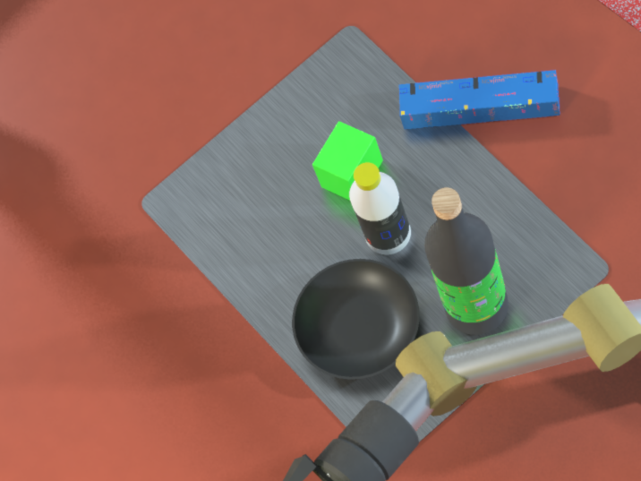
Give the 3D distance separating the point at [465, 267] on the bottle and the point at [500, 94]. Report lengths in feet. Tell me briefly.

Close to 1.1 feet.

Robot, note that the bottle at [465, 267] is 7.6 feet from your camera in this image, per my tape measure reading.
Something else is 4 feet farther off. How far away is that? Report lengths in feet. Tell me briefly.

That comes to 11.6 feet.

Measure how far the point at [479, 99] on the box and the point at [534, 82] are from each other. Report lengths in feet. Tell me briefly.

It comes to 0.2 feet.

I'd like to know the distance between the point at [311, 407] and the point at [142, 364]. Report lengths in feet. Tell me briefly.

It comes to 0.7 feet.

